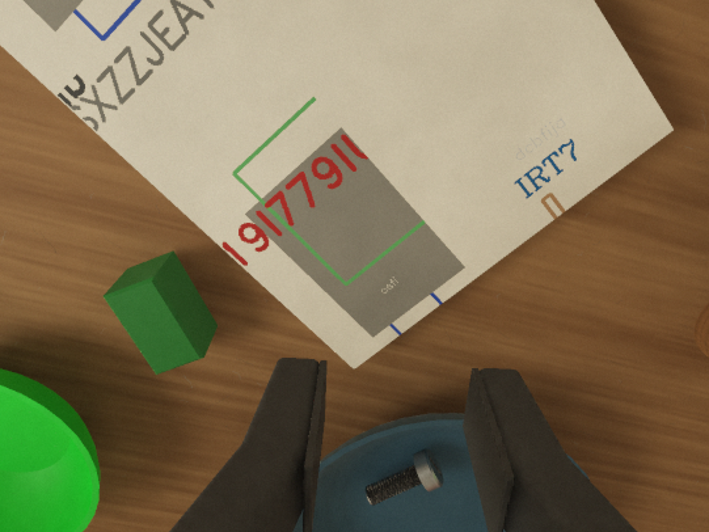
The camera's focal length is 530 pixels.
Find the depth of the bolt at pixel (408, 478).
Maybe 263 mm.

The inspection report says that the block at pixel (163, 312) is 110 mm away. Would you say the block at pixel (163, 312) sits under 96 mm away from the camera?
no

